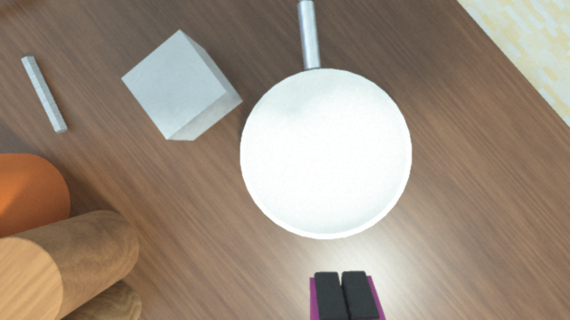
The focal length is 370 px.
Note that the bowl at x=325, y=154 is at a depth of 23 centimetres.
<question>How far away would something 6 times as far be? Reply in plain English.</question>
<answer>It works out to 138 centimetres.</answer>
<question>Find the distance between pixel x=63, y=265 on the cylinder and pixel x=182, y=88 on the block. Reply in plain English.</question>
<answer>It comes to 10.5 centimetres.</answer>
